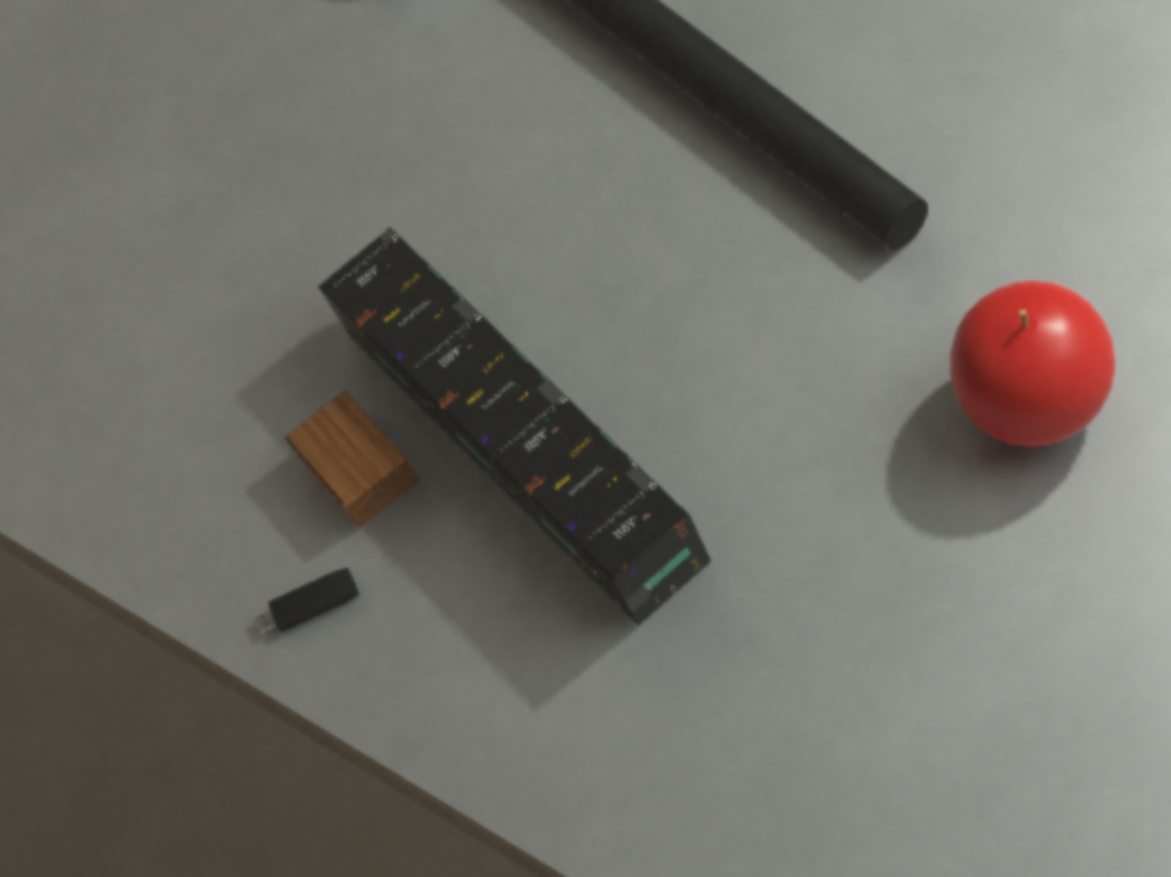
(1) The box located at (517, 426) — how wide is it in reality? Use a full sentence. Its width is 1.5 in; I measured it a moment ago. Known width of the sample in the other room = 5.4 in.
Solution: The span of the box located at (517, 426) from edge to edge is 1.5 in.
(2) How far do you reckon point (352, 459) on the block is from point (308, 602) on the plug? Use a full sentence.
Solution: The Euclidean distance from point (352, 459) on the block to point (308, 602) on the plug measures 2.1 in.
